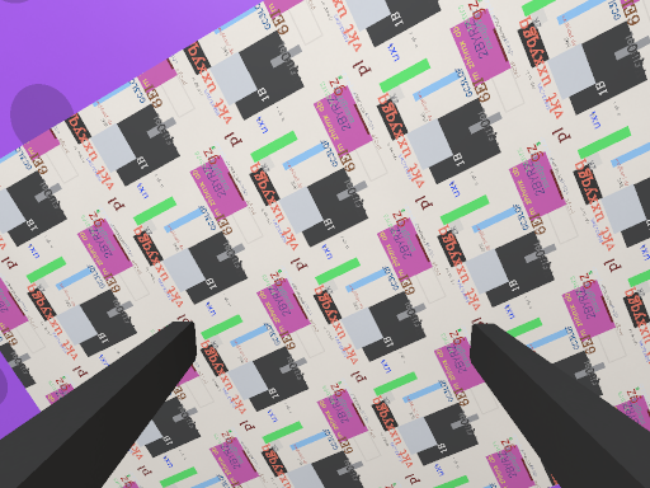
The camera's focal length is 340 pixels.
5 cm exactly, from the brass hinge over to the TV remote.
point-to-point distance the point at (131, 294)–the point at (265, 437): 8 cm
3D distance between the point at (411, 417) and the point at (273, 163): 11 cm
